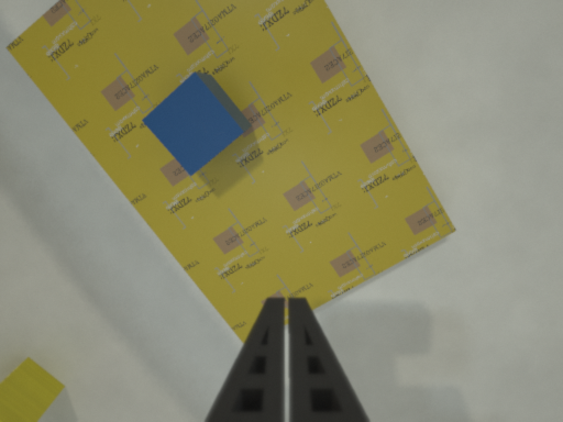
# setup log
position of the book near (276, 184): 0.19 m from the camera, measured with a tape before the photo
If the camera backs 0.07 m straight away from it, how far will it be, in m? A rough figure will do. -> It works out to 0.26 m.
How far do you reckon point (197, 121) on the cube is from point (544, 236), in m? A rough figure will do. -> Measured in 3D, the distance from point (197, 121) on the cube to point (544, 236) is 0.2 m.
